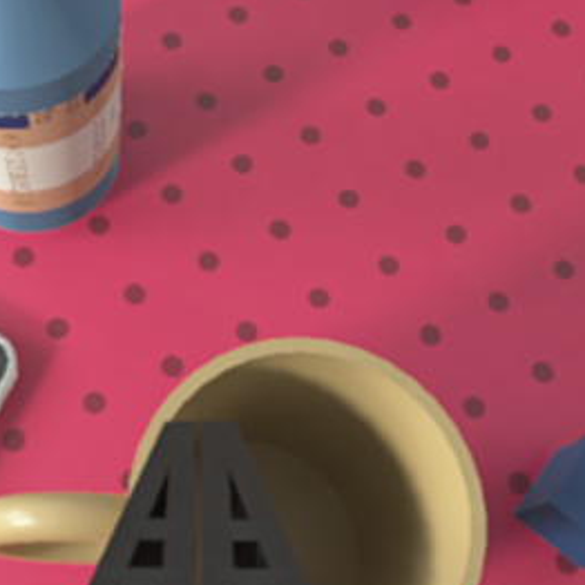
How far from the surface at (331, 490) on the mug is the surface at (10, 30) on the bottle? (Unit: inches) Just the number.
6.1

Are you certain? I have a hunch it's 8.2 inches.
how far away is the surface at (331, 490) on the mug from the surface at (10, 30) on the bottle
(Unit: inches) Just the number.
6.1

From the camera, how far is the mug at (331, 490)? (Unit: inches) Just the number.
10.9

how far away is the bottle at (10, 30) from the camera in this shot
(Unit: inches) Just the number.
8.3

